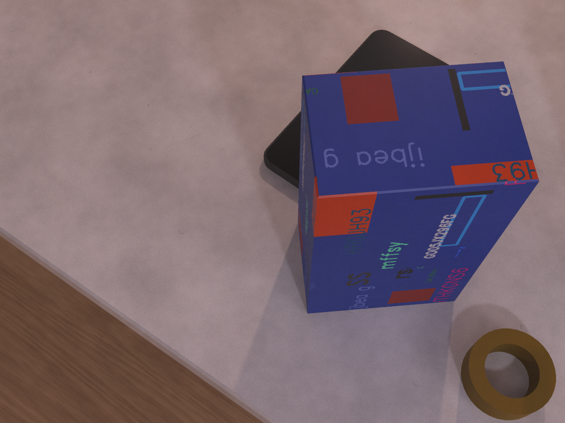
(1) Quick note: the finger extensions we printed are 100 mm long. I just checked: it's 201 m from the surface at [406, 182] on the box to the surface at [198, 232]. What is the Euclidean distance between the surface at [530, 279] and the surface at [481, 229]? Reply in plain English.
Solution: 131 mm or so.
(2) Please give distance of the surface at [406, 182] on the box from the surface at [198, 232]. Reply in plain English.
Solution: 201 m can't be right. It looks like about 201 mm.
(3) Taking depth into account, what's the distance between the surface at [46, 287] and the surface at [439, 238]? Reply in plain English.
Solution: It's about 1000 mm.
